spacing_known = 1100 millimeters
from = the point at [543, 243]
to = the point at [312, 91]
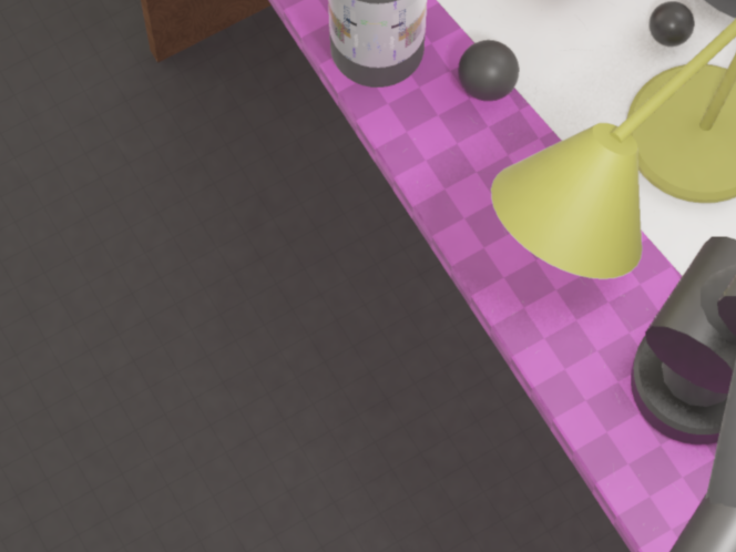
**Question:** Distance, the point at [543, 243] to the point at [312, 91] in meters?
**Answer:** 1.1

